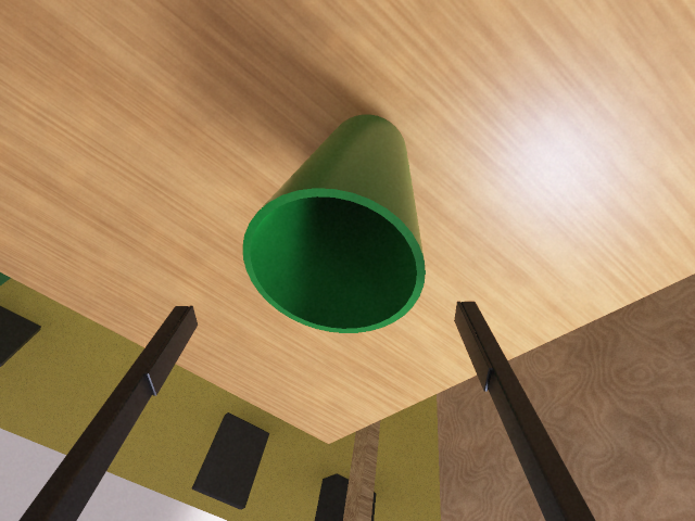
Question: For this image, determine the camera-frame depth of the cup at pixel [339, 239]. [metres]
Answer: 0.194 m

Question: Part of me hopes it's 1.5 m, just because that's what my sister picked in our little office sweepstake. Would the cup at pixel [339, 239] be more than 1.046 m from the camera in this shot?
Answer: no

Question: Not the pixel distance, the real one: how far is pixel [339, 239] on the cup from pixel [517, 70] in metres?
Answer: 0.124 m

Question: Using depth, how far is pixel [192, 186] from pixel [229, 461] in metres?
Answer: 2.223 m

